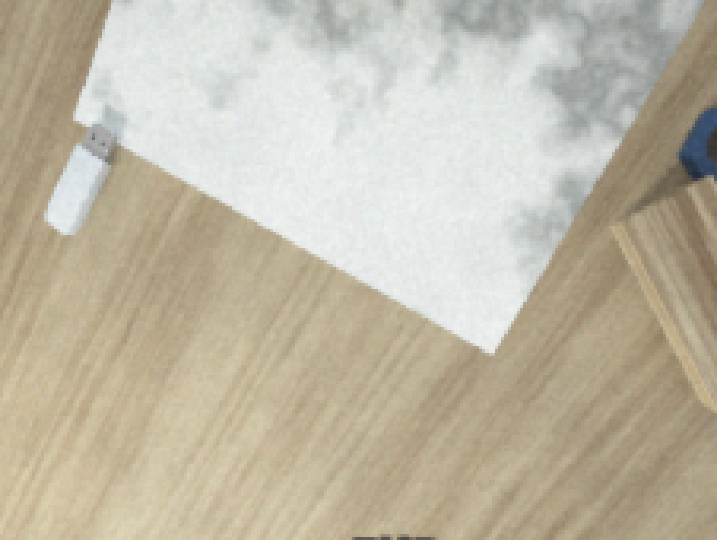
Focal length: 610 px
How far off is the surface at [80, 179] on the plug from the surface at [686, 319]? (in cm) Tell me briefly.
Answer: 25.8 centimetres or so.
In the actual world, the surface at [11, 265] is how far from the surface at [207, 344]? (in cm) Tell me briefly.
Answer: Somewhere around 11 centimetres.
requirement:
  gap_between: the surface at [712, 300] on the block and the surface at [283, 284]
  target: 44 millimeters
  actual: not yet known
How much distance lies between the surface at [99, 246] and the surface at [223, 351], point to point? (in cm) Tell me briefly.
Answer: Somewhere around 7.8 centimetres.
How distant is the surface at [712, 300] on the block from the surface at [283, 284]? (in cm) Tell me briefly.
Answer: approx 16.8 centimetres
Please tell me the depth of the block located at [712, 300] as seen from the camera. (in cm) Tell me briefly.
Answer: About 20.9 centimetres.
